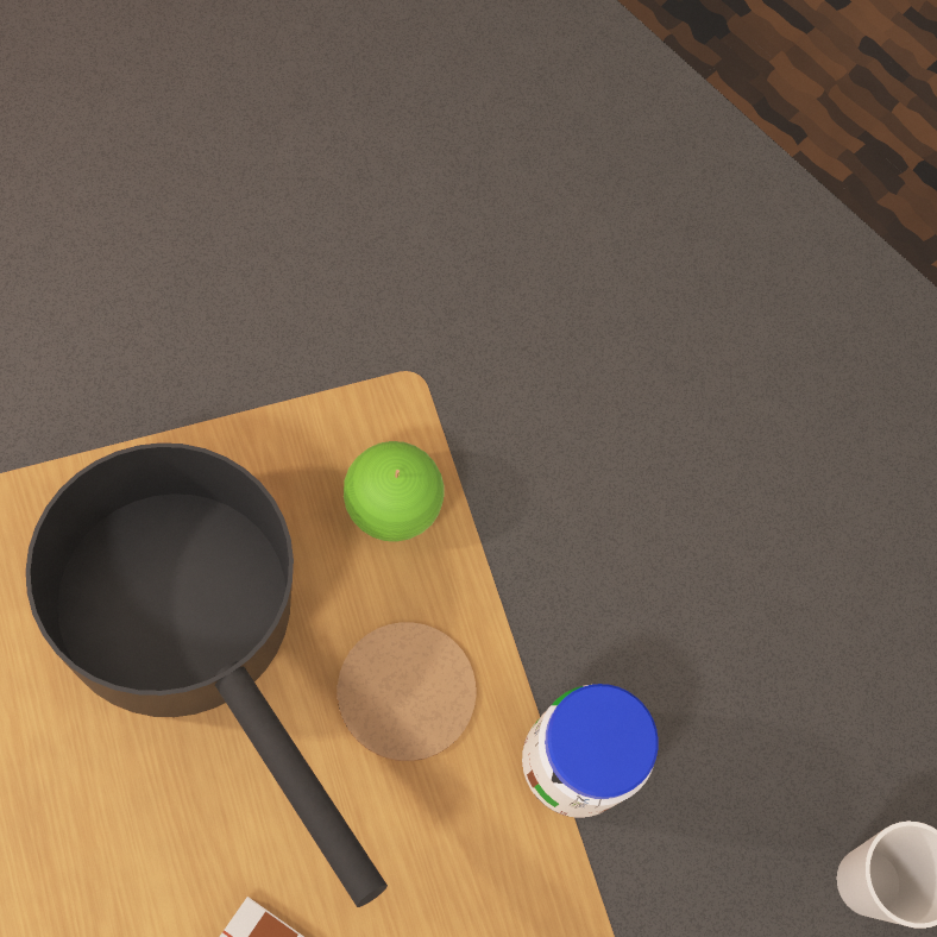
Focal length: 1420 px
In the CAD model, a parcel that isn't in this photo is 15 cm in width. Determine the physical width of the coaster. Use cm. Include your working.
Distance ≈ 100.6 cm
Edge pixels: (338, 691), (475, 691)
Size in the image = 475 - 338 = 137 px
Physical size = distance × size in the image / focal length = 100.6 × 137 / 1420 = 9.7 cm
